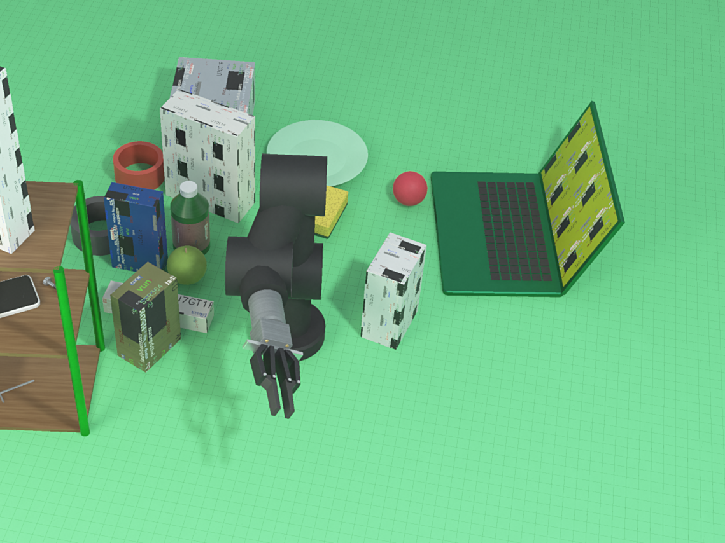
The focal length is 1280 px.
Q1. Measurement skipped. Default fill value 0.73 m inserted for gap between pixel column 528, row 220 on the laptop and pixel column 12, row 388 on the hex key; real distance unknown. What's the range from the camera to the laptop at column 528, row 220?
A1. roughly 2.44 m

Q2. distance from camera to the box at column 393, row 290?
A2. roughly 2.12 m

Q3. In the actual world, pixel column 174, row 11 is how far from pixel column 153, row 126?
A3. roughly 0.4 m

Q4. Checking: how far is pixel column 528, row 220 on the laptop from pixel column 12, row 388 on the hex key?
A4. roughly 1 m

